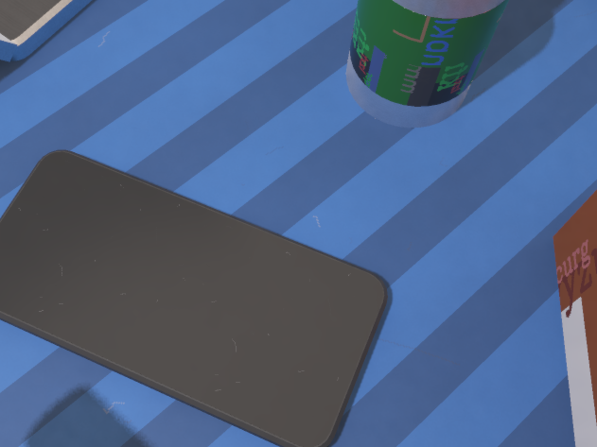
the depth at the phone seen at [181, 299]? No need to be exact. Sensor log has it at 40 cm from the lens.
40 cm
